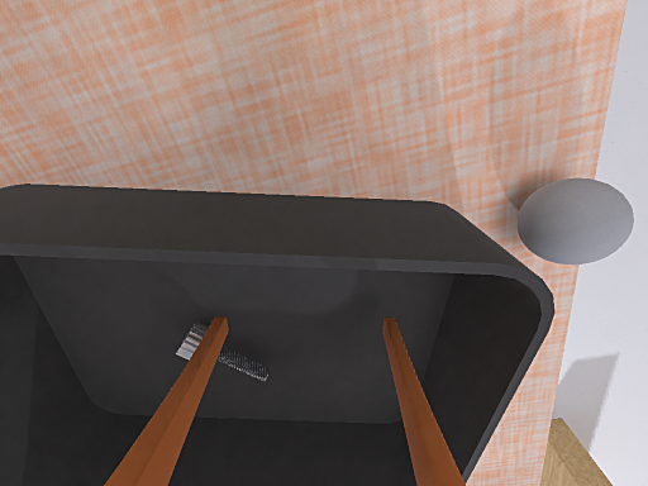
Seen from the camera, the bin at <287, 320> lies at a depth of 157mm.
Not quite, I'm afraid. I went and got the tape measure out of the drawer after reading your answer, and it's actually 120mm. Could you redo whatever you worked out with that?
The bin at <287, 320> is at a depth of 120mm.
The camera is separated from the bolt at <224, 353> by 118mm.
